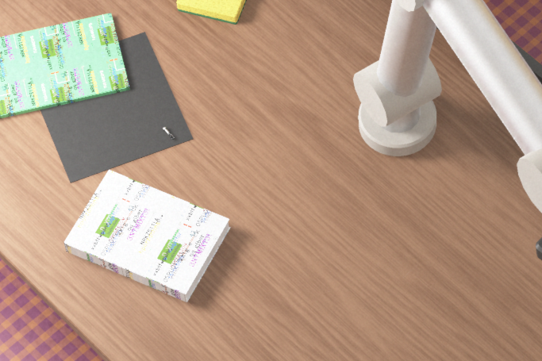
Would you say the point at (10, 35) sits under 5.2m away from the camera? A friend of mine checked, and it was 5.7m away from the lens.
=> No.
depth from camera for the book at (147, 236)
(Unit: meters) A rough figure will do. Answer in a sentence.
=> The depth of the book at (147, 236) is 5.4m.
